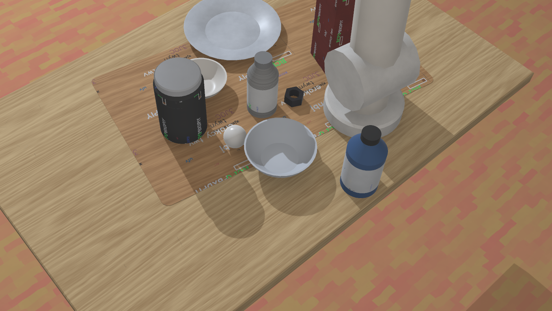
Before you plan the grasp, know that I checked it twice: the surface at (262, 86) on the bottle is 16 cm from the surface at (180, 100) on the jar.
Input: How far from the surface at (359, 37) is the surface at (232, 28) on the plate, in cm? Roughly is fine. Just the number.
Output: 39
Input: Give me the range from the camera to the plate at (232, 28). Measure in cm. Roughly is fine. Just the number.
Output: 138
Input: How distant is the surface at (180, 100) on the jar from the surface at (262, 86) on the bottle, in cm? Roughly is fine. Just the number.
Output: 16
